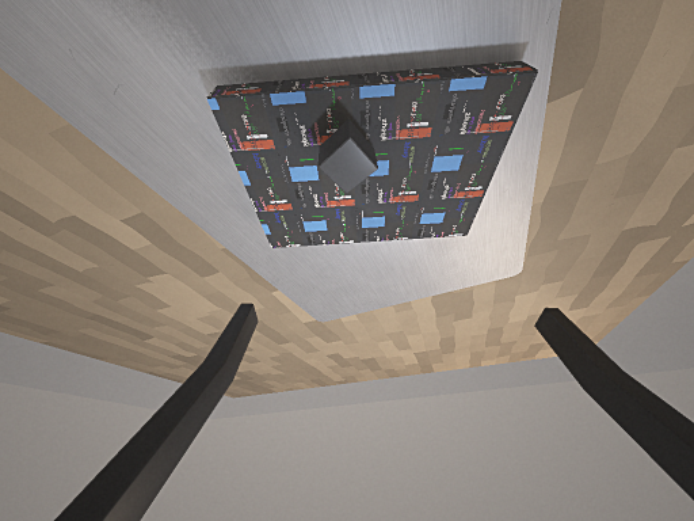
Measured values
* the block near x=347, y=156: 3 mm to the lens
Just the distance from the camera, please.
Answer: 3 mm can't be right. It looks like about 166 mm.
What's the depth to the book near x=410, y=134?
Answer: ~185 mm
